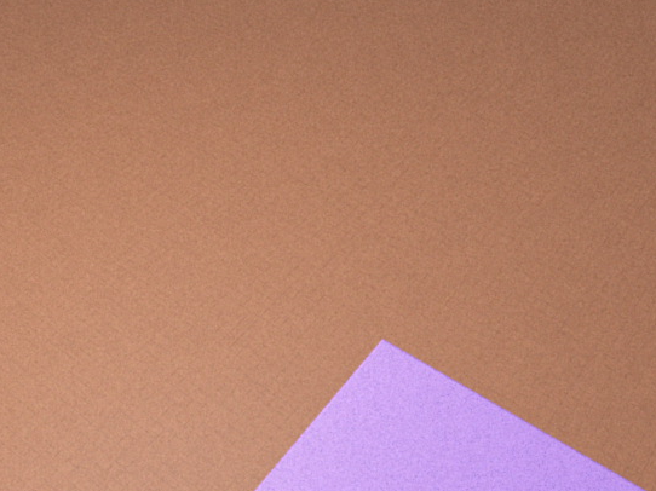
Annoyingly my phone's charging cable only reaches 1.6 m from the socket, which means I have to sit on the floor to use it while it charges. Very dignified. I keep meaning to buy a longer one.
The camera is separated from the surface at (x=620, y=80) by 1.89 m.
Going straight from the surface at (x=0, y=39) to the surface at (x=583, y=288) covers 1.75 m.
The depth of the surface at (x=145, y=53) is 2.08 m.
